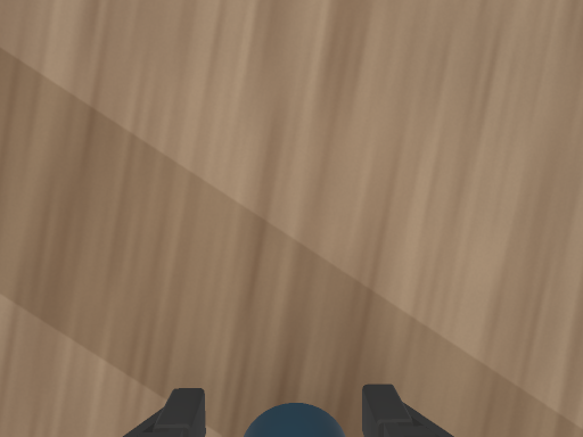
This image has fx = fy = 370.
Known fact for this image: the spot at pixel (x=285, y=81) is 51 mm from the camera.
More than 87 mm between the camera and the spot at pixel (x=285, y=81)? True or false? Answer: false
